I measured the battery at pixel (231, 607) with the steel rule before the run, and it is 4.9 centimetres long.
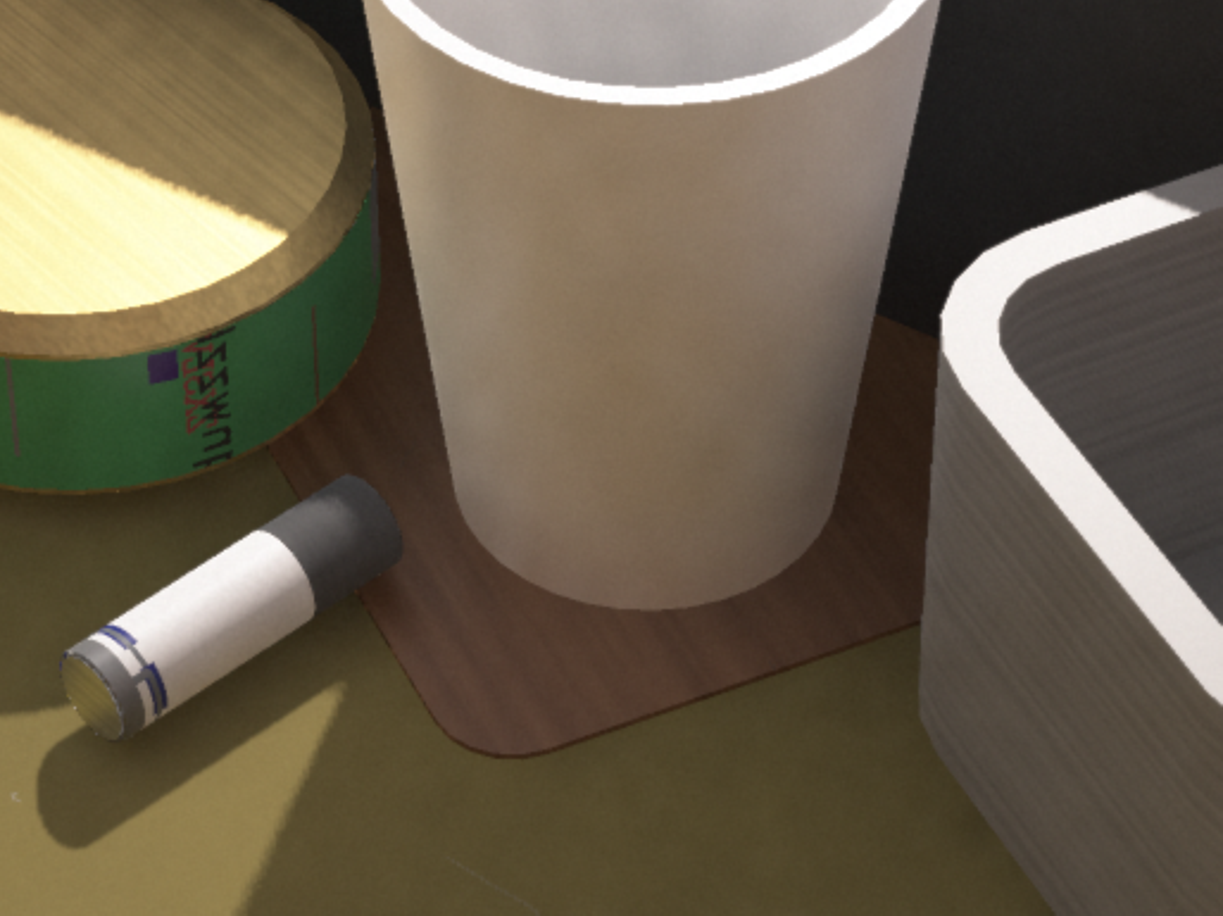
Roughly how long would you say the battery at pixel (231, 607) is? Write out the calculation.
Physical size ~ 4.9 cm (as stated)
No estimate is needed, so the answer is 4.9 cm.
